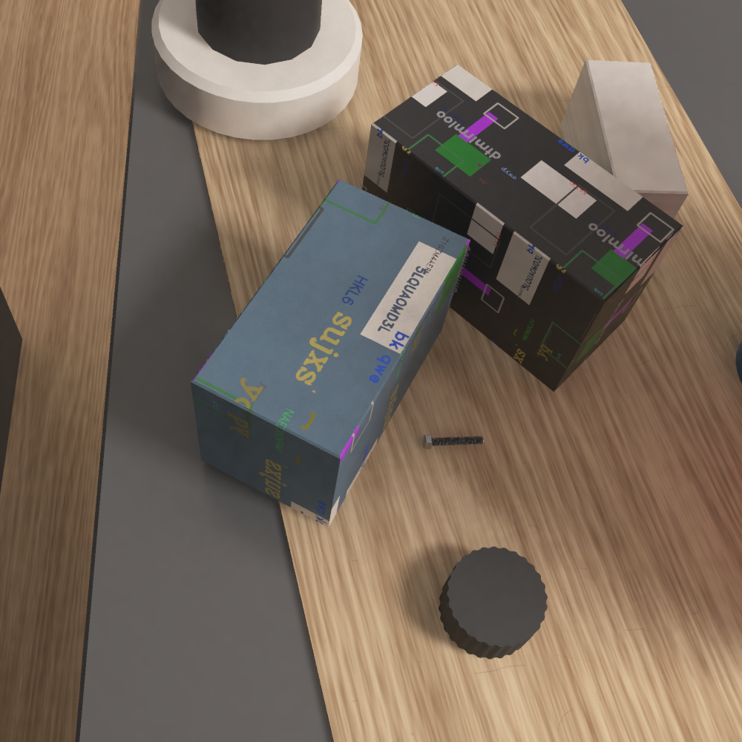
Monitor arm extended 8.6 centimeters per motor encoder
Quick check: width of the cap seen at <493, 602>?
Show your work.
Depth ≈ 37.3 cm
Edge pixels: (453, 640), (530, 564)
Apparent size = √((530 − 453)² + (640 − 564)²) = 108 px
Focal length ≈ 920 px
Actual size = depth × apparent size / focal length = 37.3 × 108 / 920 = 4.4 cm
